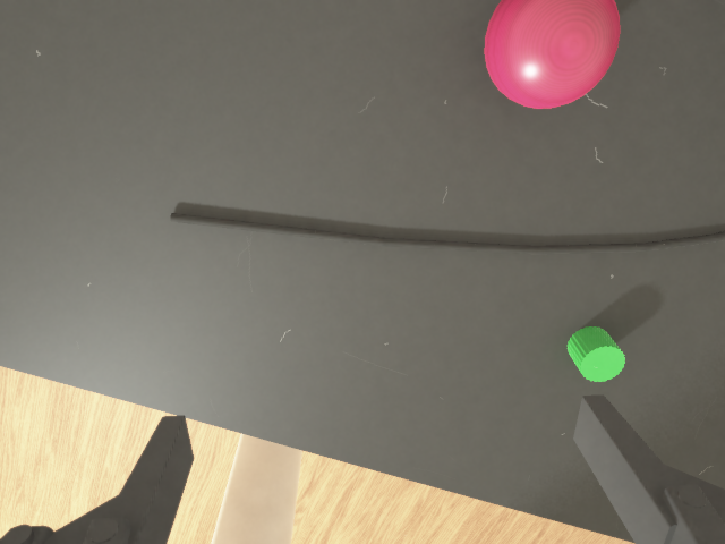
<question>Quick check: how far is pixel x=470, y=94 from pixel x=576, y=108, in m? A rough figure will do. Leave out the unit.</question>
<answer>0.04</answer>
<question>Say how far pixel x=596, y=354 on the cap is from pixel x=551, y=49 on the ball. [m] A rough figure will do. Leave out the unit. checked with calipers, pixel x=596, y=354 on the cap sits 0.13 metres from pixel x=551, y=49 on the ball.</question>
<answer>0.13</answer>
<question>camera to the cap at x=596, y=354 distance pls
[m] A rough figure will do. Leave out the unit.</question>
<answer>0.21</answer>
